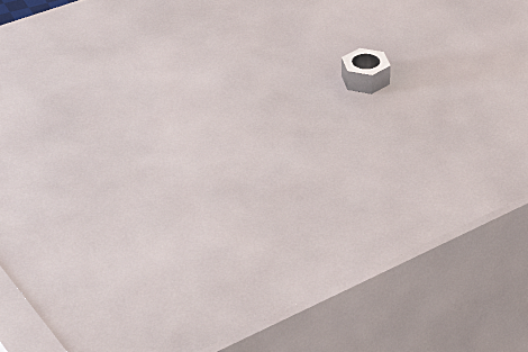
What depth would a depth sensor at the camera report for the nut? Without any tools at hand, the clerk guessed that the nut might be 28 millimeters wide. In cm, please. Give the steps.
Actual size ≈ 2.1 cm
Edge pixels: (342, 71), (389, 71)
Size in the image = 389 - 342 = 47 px
Focal length ≈ 1460 px
Depth = focal length · actual size / size in the image = 1460 · 2.1 / 47 = 65.2 cm
